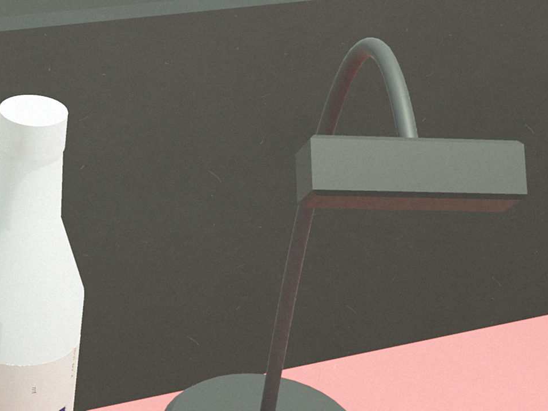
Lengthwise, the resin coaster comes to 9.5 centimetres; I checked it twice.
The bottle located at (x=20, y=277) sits 85.1 centimetres from the camera.
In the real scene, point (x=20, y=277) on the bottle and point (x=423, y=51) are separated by 56.2 centimetres, point to point.
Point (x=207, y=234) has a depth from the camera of 133 centimetres.
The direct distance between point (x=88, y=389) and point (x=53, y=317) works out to 49.3 centimetres.
